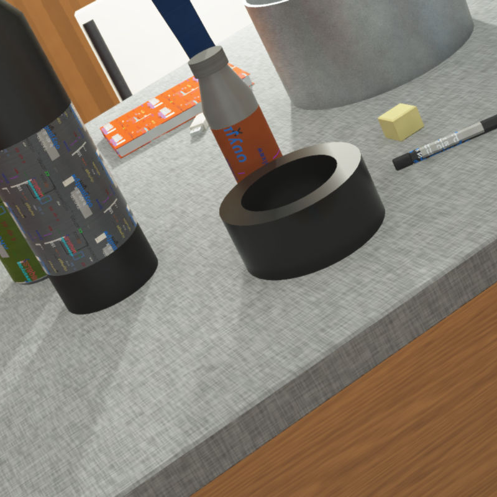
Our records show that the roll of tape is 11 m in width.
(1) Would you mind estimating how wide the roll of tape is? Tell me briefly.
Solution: It looks closer to 10.7 centimeters, so I'd double-check that 11 m.
